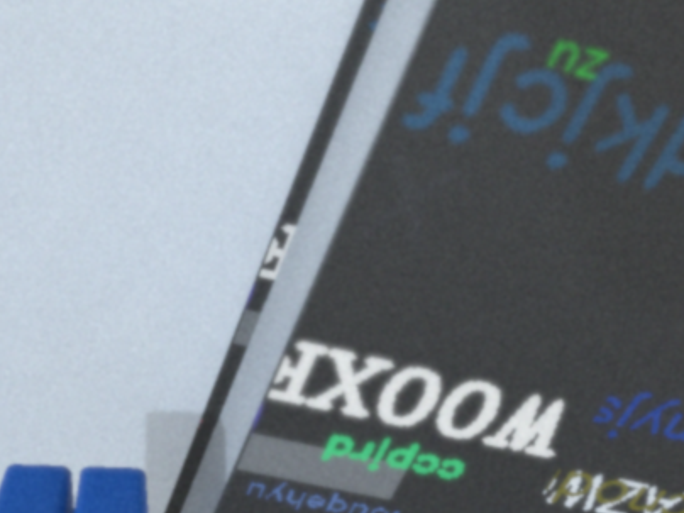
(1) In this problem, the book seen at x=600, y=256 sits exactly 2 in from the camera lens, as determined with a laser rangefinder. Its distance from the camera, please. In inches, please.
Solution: 2 in
